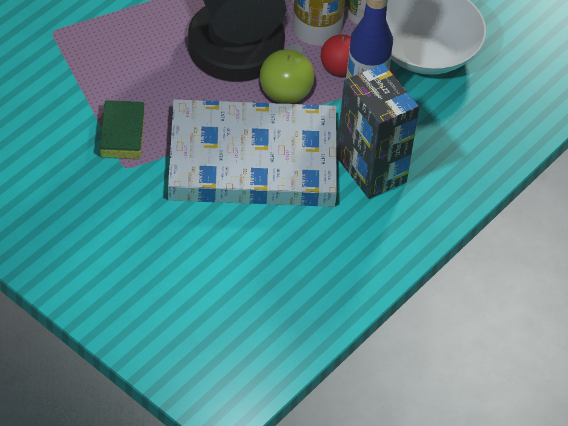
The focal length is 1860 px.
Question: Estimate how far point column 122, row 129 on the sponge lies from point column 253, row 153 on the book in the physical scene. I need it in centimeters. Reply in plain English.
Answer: I'd say 19 centimeters.

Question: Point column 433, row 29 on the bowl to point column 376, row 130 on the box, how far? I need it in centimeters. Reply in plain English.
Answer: About 37 centimeters.

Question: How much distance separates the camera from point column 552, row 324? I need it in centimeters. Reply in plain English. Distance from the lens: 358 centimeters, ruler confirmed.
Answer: According to the information above, 358 centimeters.

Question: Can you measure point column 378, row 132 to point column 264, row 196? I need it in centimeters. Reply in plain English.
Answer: I get 20 centimeters.

